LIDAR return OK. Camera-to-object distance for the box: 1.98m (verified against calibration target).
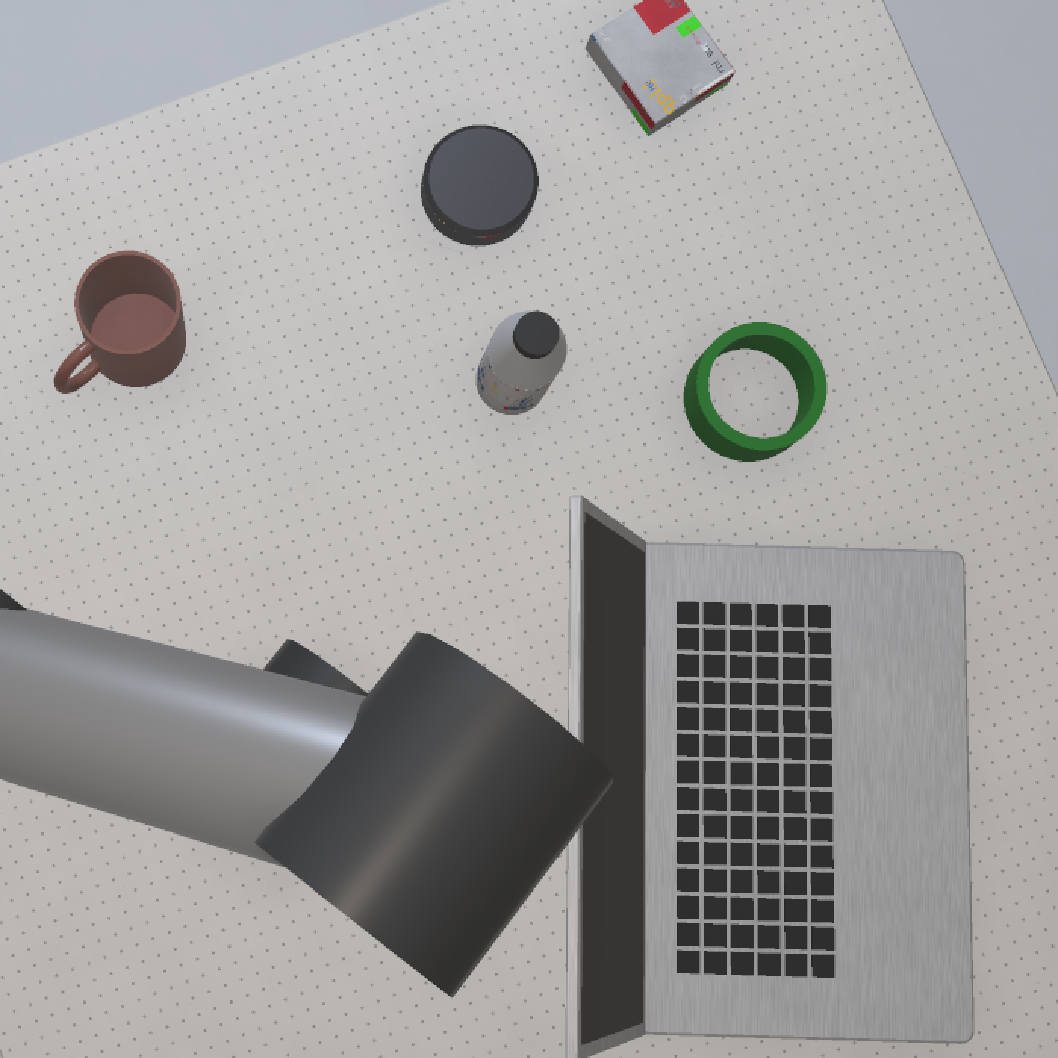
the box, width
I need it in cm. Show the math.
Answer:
Distance = 198.0 cm (your figure)
Edges: (616, 90), (702, 28)
Size in pixels = √((702 - 616)² + (90 - 28)²) = 106 px
Focal length ≈ 2130 px
Real size = distance × size in pixels / focal length = 198.0 × 106 / 2130 = 9.9 cm
